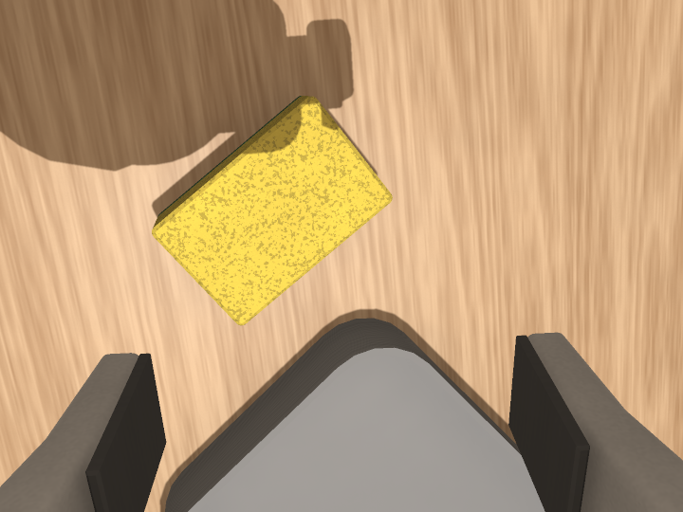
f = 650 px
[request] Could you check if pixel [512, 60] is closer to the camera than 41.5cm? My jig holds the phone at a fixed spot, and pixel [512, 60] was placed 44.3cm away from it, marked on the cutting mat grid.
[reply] No
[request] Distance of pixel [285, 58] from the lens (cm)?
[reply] Around 41.4cm
